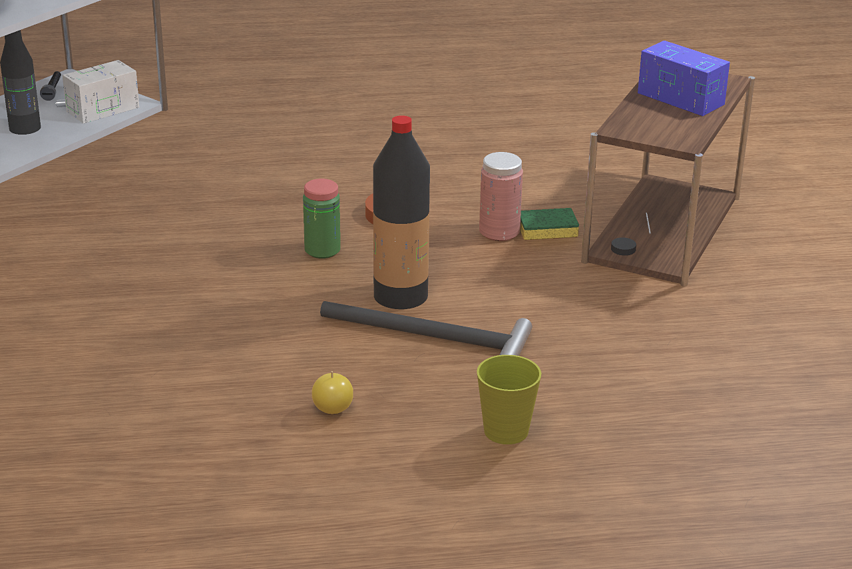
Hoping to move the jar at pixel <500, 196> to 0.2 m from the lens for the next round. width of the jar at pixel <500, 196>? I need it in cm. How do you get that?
Distance: about 263.8 cm
Opposite edges: (480, 195), (521, 197)
Span in the image = sqrt((521 - 480)^2 + (197 - 195)^2) = 41 px
Focal length: about 1560 px
Actual span = distance * span in the image / focal length = 263.8 * 41 / 1560 = 6.9 cm
